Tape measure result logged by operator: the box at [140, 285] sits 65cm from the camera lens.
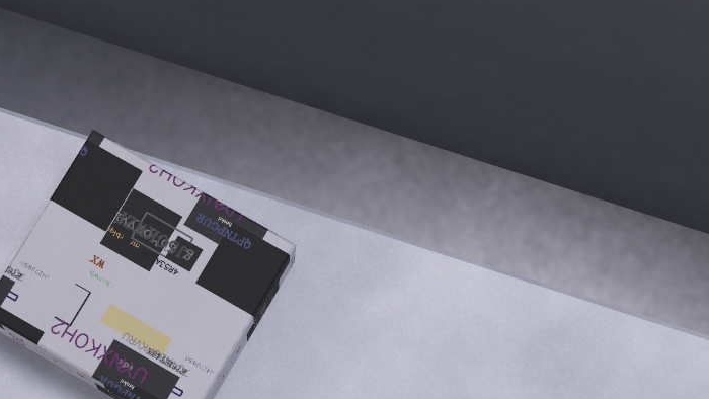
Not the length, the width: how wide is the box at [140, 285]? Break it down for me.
Distance from the camera ~ 65.0 cm, as given
Edges: (35, 223), (244, 344)
Size in the image = sqrt((244 - 35)**2 + (344 - 223)**2) = 241 px
Focal length ~ 1960 px
Real size = distance from the camera * size in the image / focal length = 65.0 * 241 / 1960 = 8.0 cm
